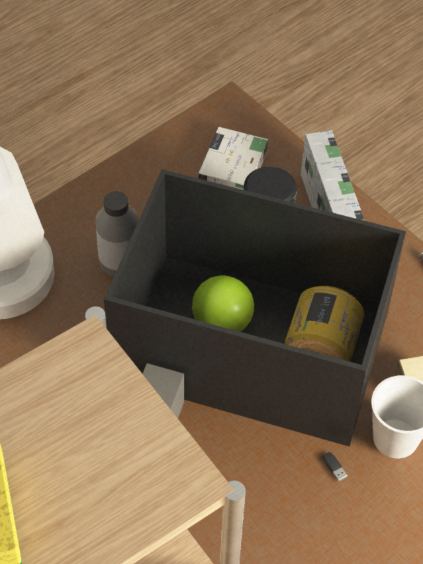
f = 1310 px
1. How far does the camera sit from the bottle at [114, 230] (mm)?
1616 mm
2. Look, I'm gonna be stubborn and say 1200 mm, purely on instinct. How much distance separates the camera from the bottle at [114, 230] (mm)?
1616 mm
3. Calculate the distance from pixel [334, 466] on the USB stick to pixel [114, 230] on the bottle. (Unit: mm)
392 mm
